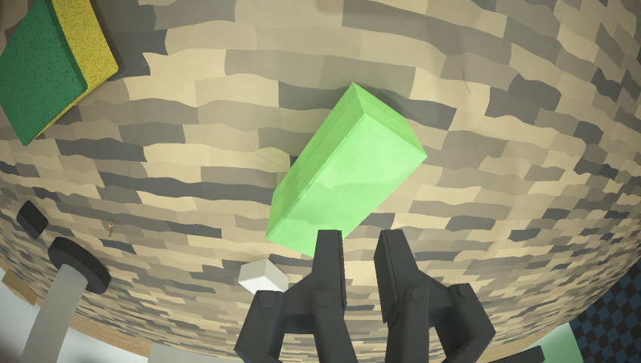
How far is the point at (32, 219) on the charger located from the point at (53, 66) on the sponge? 22.3 cm
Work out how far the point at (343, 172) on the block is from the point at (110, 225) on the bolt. 20.5 cm
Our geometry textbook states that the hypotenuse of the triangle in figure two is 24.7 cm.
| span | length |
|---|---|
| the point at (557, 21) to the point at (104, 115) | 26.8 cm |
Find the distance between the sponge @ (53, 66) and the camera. 7.5 cm
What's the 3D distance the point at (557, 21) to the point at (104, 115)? 26.8 cm
